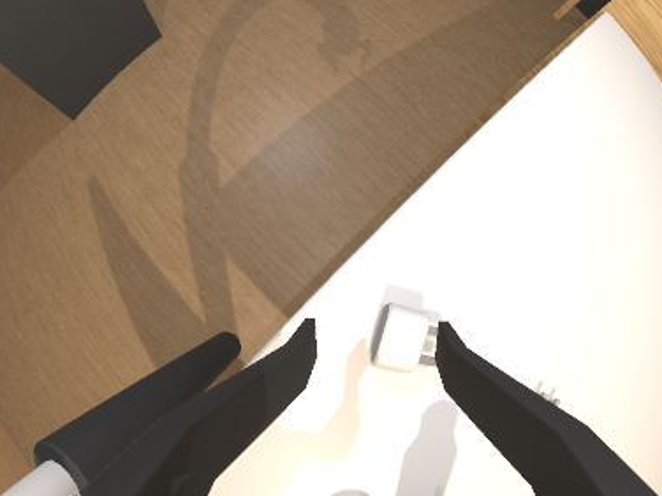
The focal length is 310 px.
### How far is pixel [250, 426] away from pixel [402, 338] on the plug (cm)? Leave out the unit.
13.5

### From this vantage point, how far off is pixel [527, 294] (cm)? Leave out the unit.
22

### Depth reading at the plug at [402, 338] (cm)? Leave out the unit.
19.1

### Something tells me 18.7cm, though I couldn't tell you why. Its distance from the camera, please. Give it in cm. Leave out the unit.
19.1

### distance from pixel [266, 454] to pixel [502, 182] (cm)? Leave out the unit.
29.4

